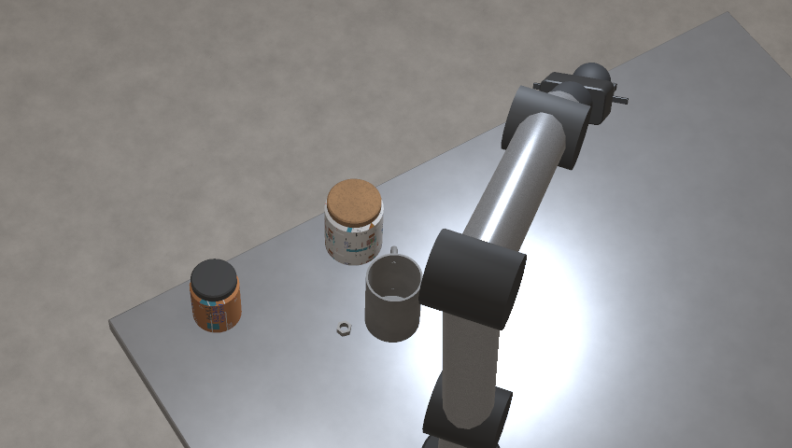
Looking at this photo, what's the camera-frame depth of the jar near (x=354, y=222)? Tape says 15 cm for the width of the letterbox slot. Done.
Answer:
That's 251 cm.
